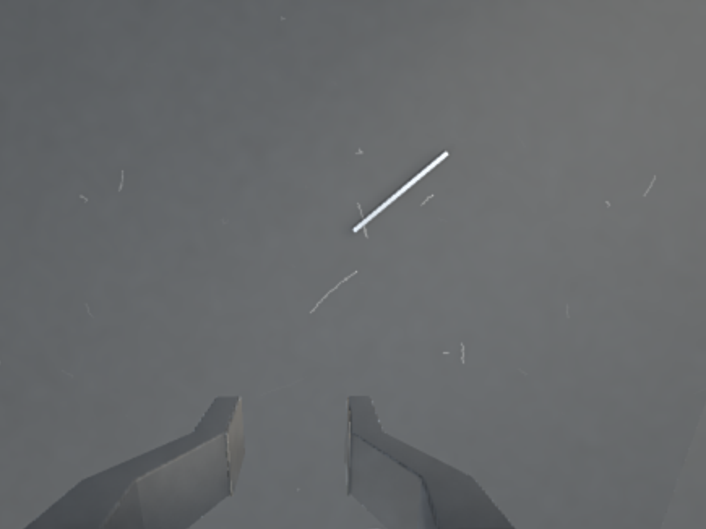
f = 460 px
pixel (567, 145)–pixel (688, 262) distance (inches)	5
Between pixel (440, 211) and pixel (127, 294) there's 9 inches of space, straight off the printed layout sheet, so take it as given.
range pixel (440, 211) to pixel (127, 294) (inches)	9
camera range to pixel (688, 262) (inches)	13
